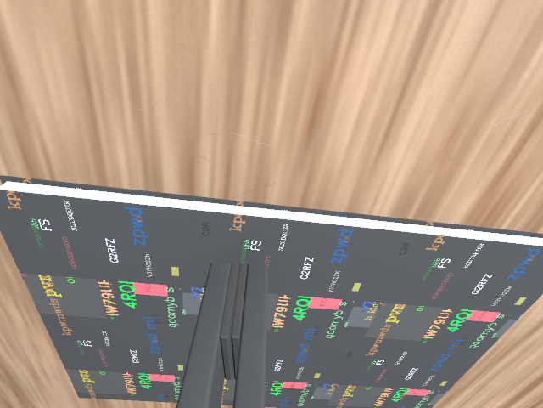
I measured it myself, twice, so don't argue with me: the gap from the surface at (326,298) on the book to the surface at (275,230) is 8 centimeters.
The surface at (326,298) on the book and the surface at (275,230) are 8 centimeters apart.
